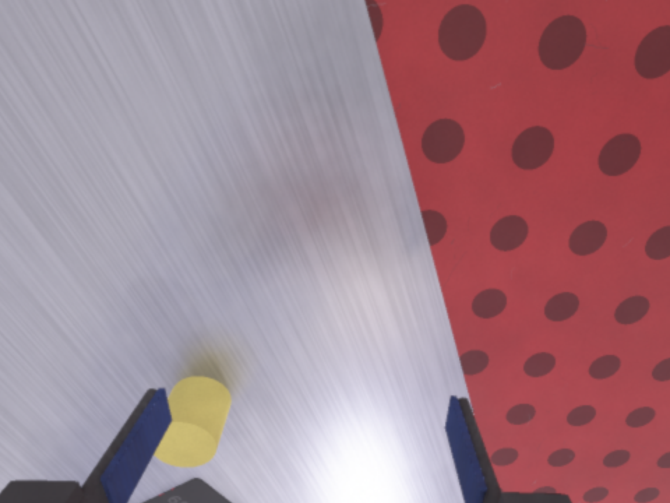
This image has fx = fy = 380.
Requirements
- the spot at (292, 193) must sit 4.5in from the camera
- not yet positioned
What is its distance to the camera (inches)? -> 5.1
